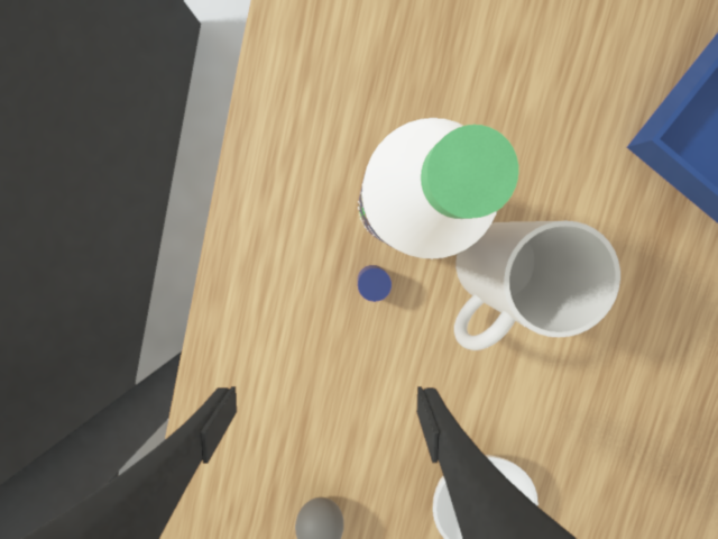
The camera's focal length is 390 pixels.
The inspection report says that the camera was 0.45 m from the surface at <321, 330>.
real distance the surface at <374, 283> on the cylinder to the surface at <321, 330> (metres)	0.091
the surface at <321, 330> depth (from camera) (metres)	0.45
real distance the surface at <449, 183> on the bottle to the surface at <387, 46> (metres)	0.323
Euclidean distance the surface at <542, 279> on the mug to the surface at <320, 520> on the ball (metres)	0.354
